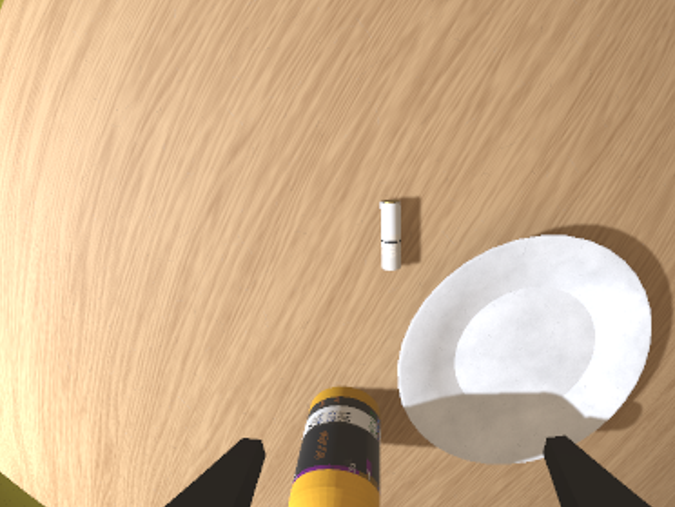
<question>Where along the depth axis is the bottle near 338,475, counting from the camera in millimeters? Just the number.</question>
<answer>253</answer>
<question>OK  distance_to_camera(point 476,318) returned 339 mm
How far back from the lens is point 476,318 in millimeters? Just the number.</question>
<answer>339</answer>
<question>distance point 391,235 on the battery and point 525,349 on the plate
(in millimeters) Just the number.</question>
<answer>167</answer>
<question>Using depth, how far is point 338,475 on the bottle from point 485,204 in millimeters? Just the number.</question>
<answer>237</answer>
